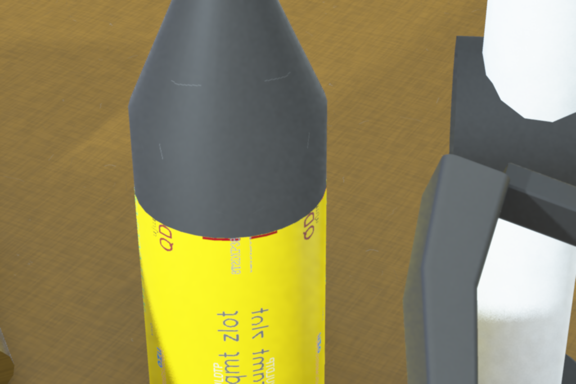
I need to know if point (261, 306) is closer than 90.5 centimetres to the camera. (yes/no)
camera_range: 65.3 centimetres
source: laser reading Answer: Yes
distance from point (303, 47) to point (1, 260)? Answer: 34.2 centimetres
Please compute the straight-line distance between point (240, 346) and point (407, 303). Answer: 31 centimetres
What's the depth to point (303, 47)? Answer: 114.2 centimetres
